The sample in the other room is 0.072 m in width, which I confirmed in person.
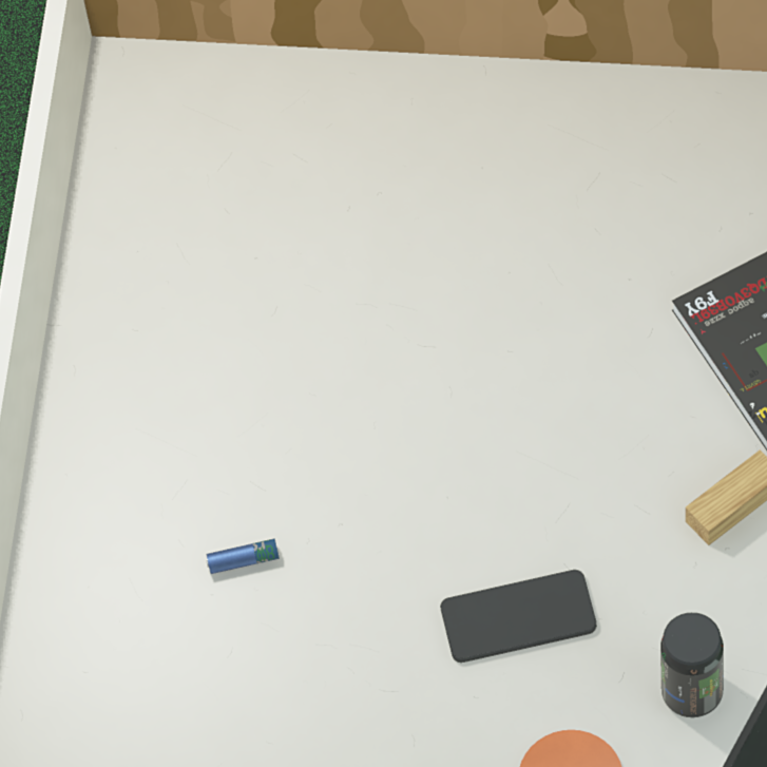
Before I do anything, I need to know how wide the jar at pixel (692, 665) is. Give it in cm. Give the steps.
Distance ≈ 419.3 cm
Endpoints: (660, 664), (723, 664)
Span in the image = 723 - 660 = 63 px
Focal length ≈ 4440 px
True span = distance × span in the image / focal length = 419.3 × 63 / 4440 = 5.9 cm
